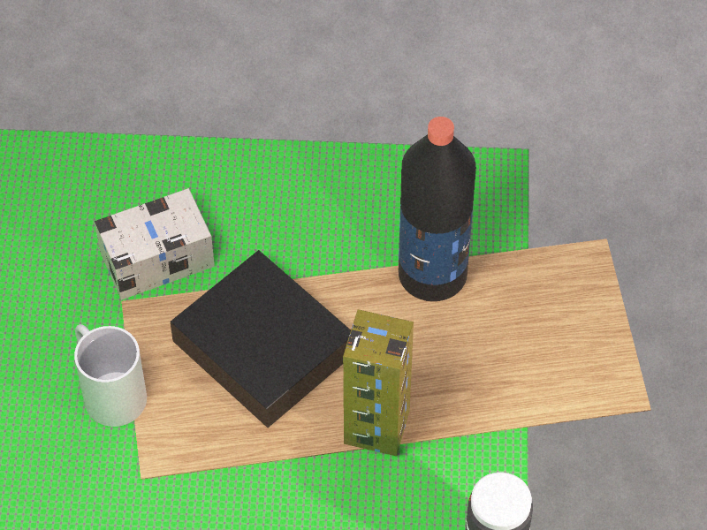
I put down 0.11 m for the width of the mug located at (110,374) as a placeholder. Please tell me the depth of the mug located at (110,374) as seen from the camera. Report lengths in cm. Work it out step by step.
Physical size ≈ 7.5 cm
Edges: (79, 378), (141, 368)
Apparent size = sqrt((141 - 79)^2 + (378 - 368)^2) = 63 px
Focal length ≈ 2140 px
Distance = focal length * physical size / apparent size = 2140 * 7.5 / 63 = 254.8 cm
